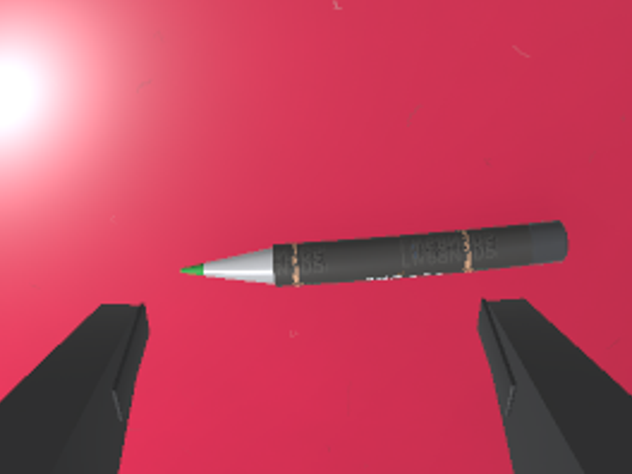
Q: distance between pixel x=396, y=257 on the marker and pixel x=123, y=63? 11.2 centimeters
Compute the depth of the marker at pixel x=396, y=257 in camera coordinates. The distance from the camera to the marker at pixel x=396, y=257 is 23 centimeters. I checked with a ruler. 23 centimeters
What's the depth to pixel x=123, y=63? 20.8 centimeters
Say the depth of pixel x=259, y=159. 22.6 centimeters
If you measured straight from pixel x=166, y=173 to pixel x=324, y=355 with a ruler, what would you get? 9.8 centimeters
